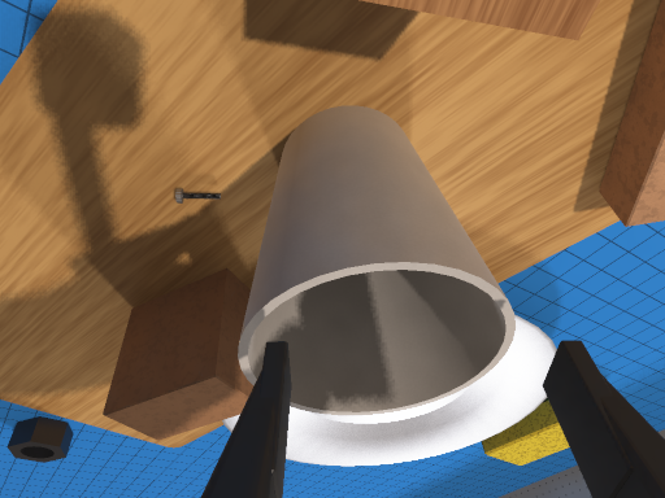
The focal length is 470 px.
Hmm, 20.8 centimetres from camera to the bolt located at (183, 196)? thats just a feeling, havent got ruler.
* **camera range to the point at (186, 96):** 19.2 centimetres
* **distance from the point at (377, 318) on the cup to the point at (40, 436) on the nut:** 32.3 centimetres
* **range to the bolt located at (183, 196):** 22.3 centimetres
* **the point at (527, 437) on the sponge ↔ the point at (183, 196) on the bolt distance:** 36.1 centimetres
